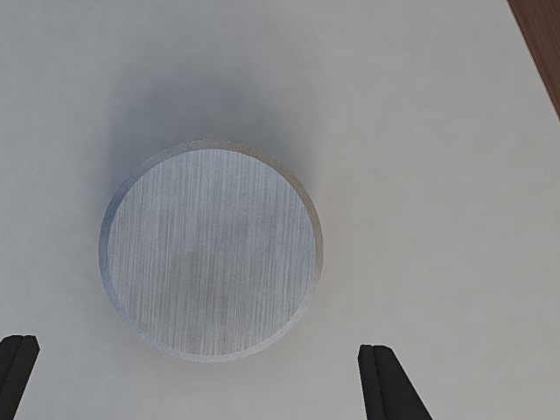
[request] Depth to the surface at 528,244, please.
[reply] Approximately 10.3 inches
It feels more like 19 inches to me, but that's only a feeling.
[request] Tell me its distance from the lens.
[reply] Approximately 10.3 inches
